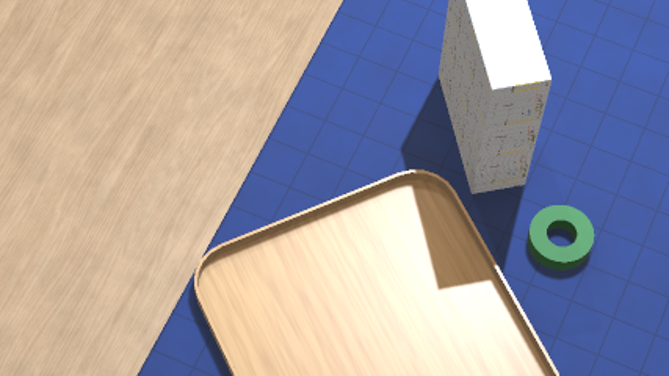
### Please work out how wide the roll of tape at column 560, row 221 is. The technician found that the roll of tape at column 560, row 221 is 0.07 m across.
0.07 m.

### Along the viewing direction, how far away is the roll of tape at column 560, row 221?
About 1.68 m.

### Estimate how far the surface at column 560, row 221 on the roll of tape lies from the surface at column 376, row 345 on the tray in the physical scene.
About 0.25 m.

